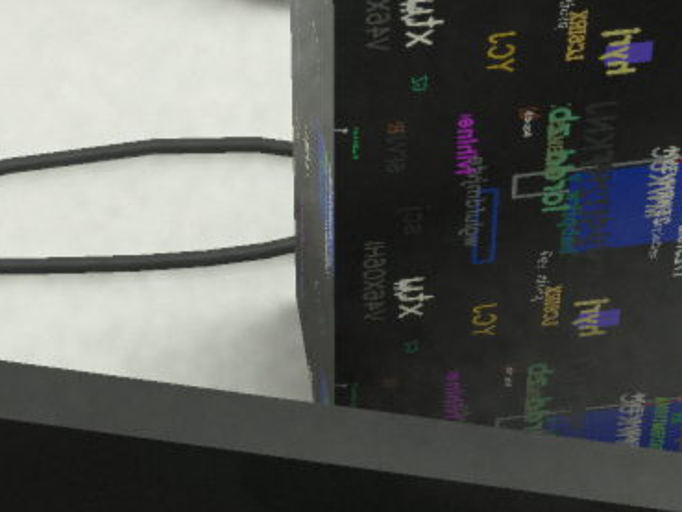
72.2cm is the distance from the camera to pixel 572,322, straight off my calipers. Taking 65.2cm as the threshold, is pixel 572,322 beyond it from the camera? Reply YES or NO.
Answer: YES
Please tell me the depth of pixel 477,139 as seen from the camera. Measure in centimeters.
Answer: 66.2cm
